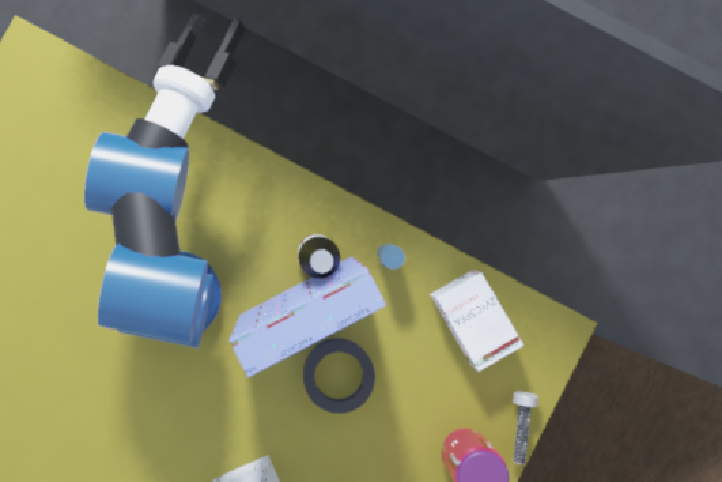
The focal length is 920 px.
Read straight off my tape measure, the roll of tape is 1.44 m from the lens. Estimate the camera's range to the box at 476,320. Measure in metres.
1.41
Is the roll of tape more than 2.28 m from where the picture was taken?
no
